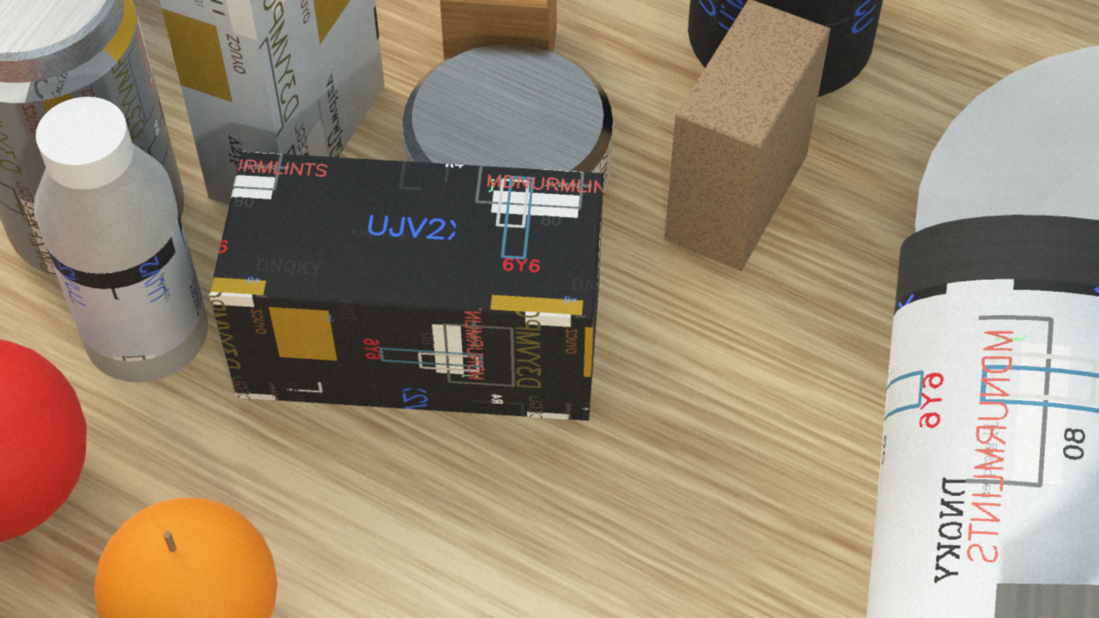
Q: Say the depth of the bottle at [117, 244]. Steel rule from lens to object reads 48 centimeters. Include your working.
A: Depth ≈ 48.0 cm (given)
No estimate is needed, so the answer is 48.0 cm.
